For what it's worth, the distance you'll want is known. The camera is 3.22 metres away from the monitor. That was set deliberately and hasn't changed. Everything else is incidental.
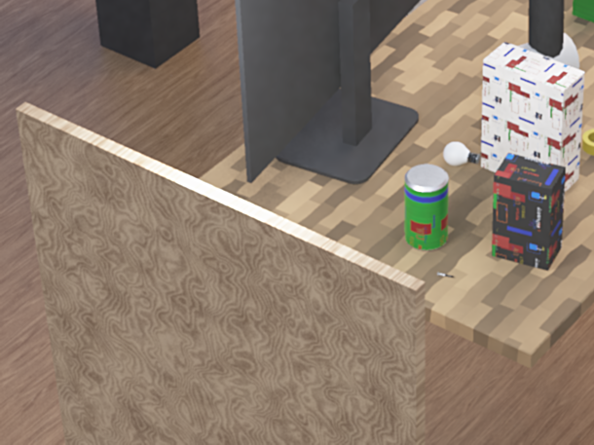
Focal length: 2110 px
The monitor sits 3.22 metres from the camera.
